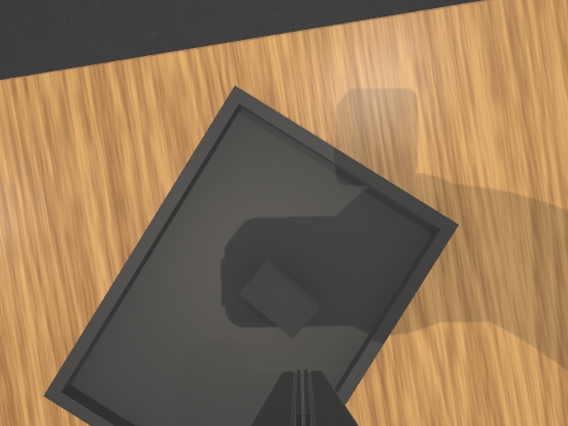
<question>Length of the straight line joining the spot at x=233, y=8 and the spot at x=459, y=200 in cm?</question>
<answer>Around 111 centimeters</answer>
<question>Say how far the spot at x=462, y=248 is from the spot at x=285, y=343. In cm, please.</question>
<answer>Around 12 centimeters</answer>
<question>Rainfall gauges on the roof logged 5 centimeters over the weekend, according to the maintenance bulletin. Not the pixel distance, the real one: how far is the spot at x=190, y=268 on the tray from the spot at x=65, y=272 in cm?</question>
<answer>Around 8 centimeters</answer>
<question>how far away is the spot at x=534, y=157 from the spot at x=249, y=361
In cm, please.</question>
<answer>Around 20 centimeters</answer>
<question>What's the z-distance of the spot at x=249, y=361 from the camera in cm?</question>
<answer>Around 20 centimeters</answer>
